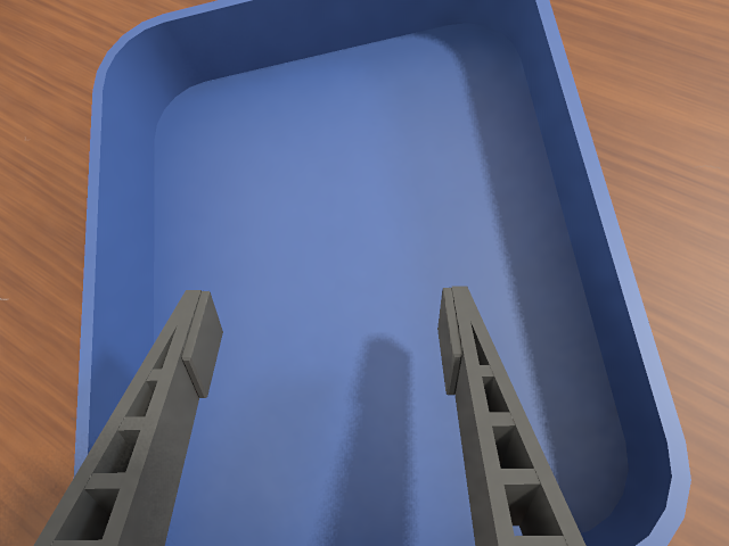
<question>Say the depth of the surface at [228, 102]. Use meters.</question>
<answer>0.189 metres.</answer>
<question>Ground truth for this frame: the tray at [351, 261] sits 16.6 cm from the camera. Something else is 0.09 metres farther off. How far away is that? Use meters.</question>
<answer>0.256 metres.</answer>
